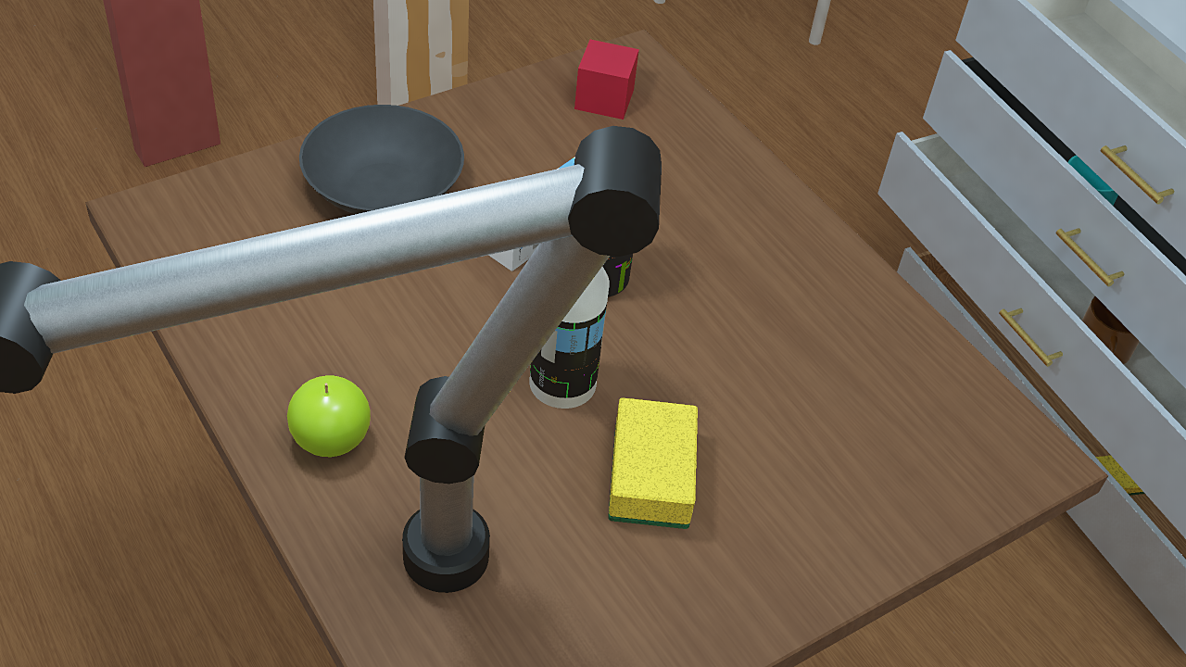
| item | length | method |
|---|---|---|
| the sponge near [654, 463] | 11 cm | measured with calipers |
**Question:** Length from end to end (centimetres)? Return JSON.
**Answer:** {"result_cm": 11}

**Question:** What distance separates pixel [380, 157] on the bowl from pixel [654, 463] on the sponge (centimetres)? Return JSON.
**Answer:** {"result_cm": 49}

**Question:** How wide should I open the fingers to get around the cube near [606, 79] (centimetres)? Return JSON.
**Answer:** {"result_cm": 6.3}

